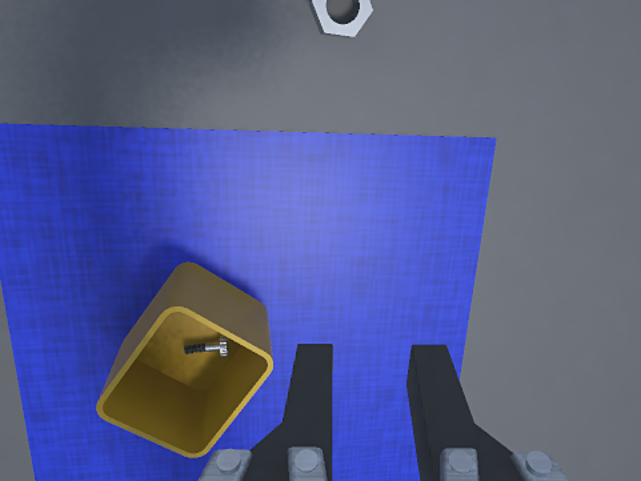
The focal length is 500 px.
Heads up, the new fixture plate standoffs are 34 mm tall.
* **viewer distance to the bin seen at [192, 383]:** 456 mm
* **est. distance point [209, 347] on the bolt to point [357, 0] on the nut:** 298 mm
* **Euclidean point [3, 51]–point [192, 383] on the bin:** 298 mm
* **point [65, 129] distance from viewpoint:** 373 mm
